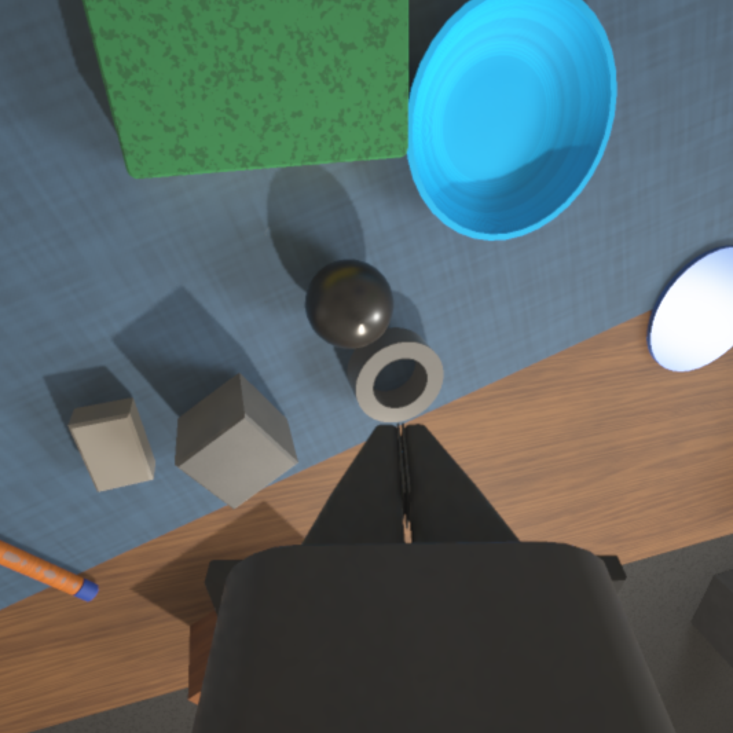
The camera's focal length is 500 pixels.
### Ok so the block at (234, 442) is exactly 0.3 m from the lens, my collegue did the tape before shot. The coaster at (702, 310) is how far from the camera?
0.427 m

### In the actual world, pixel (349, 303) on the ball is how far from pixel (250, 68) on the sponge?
0.123 m

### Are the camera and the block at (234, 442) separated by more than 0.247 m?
yes

